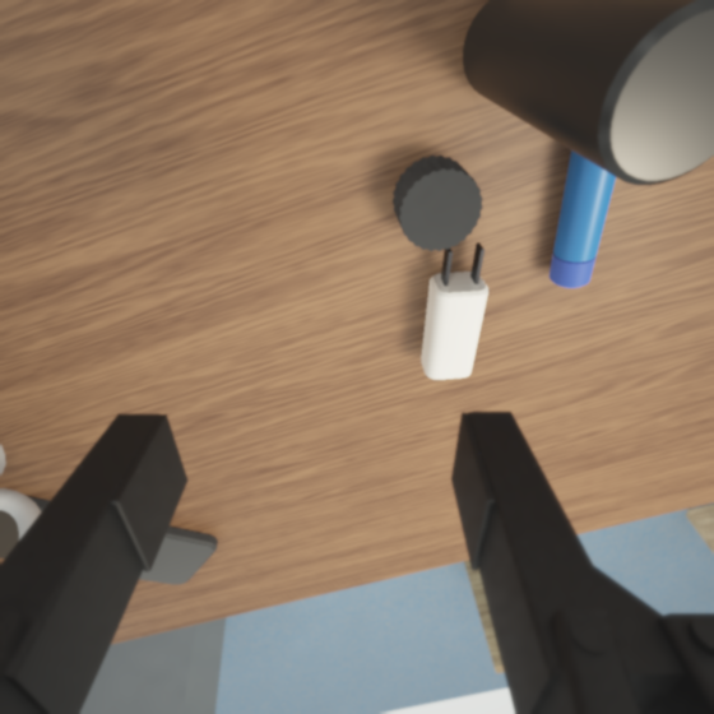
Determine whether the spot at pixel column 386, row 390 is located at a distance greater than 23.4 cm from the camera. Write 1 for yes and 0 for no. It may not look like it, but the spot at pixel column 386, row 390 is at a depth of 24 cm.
1

